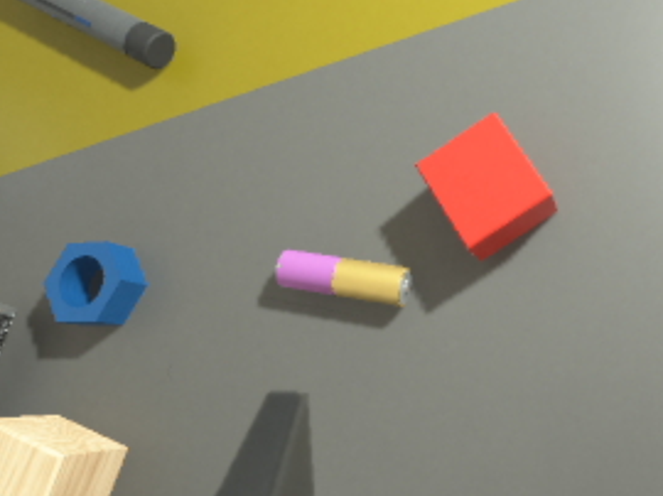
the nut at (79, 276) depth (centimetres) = 32
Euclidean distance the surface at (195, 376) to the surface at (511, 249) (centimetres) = 14
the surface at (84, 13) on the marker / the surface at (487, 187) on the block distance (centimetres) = 21
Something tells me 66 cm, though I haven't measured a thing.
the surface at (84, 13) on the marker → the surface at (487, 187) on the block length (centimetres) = 21
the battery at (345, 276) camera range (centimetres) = 26
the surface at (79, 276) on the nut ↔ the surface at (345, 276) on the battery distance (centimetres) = 12
